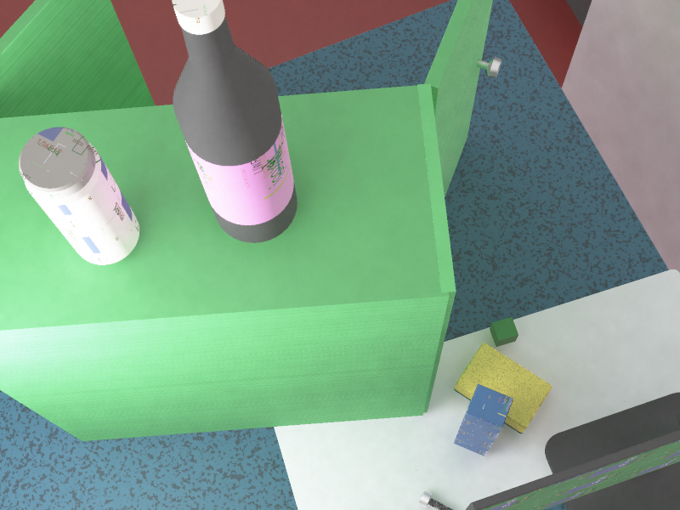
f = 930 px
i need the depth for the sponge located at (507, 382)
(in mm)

1242

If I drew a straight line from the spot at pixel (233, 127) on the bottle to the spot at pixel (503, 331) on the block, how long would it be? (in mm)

717

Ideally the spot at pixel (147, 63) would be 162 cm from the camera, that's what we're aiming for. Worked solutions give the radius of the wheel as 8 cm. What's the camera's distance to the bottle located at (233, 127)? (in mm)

653

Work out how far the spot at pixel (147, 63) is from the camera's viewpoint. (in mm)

2364

